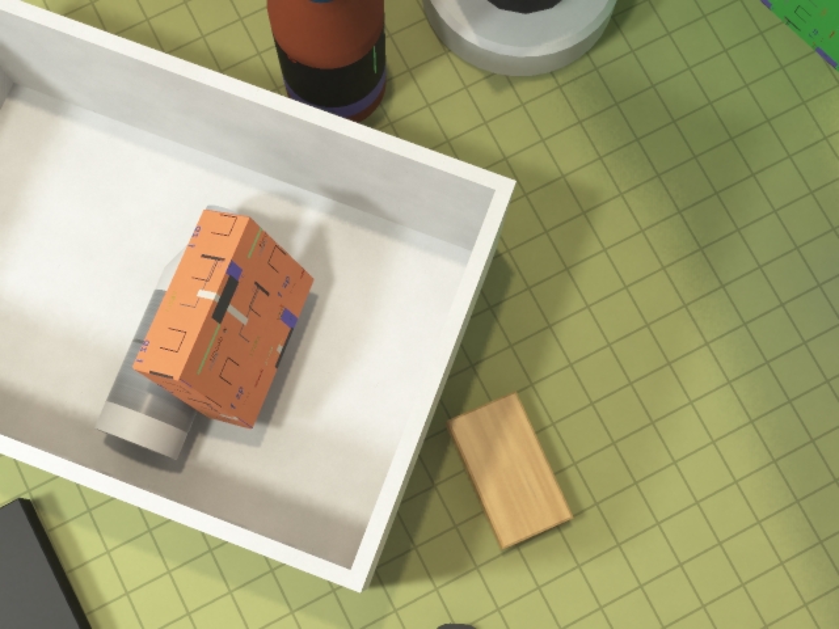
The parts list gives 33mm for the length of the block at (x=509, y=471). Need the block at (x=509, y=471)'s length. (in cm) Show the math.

True size = 3.3 cm (your figure)
So the length is 3.3 cm.
